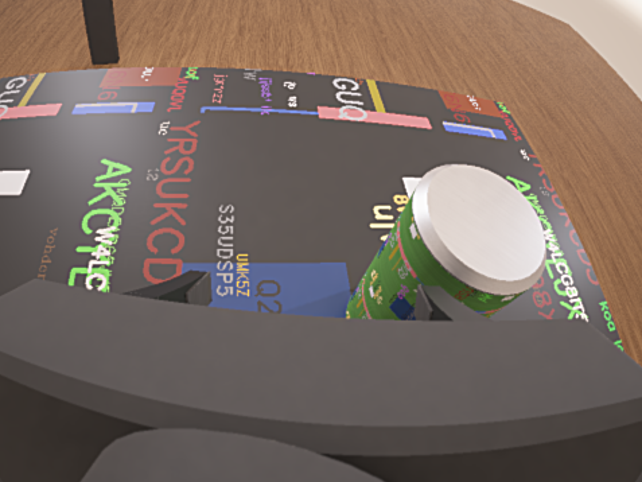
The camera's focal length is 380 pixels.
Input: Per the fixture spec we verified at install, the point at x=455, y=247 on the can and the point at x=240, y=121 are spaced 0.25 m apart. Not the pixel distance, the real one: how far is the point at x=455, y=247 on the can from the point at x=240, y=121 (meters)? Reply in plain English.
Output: Between the point at x=455, y=247 on the can and the point at x=240, y=121, the distance is 0.25 m.
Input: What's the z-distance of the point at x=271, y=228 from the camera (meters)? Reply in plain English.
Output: Measured from the camera, the point at x=271, y=228 is 0.269 m away.
